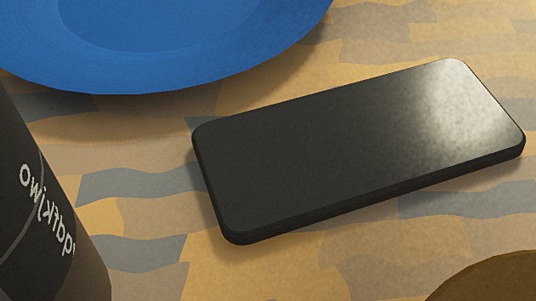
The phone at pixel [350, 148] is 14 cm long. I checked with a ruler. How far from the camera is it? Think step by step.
Real size = 14.0 cm, as given
Opposite edges: (207, 189), (493, 97)
Size in the image = sqrt((493 - 207)^2 + (189 - 97)^2) = 300 px
Focal length: about 590 px
Depth = focal length * real size / size in the image = 590 * 14.0 / 300 = 27.5 cm
